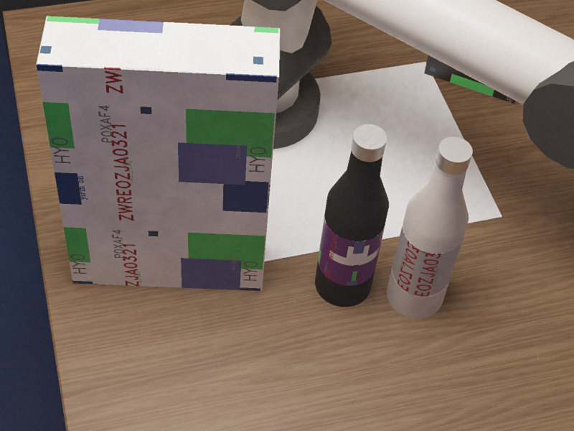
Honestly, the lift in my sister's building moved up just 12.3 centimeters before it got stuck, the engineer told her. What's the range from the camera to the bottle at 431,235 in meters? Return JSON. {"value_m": 1.005}
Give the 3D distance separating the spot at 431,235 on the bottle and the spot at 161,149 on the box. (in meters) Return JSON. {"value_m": 0.264}
